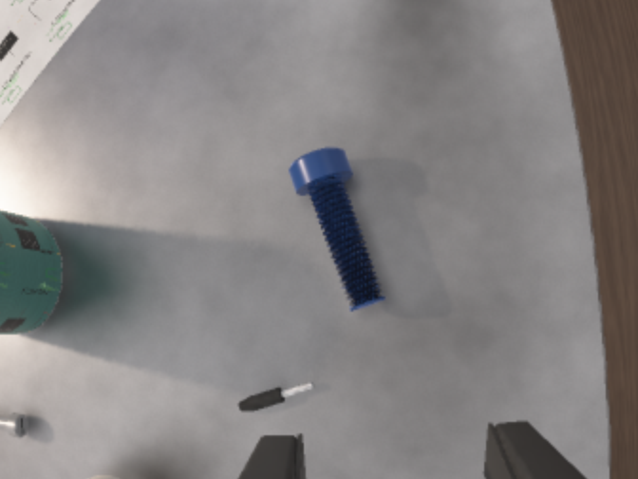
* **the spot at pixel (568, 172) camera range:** 31.7 cm
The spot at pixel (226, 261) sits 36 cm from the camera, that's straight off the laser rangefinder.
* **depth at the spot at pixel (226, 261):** 36 cm
